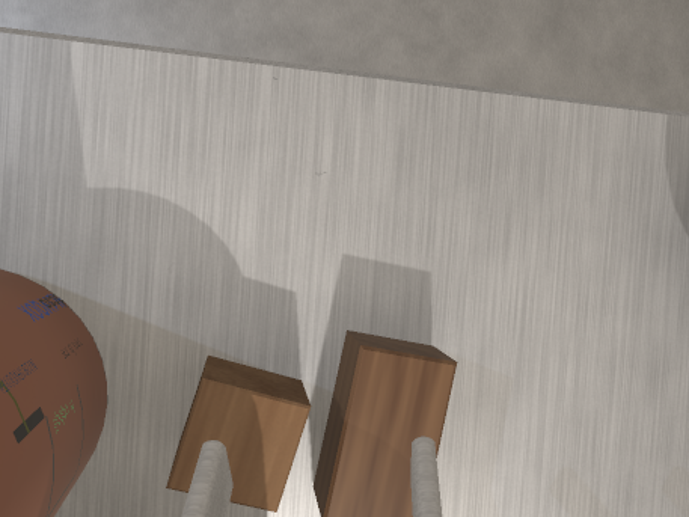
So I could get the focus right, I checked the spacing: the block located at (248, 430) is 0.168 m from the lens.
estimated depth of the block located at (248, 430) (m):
0.168
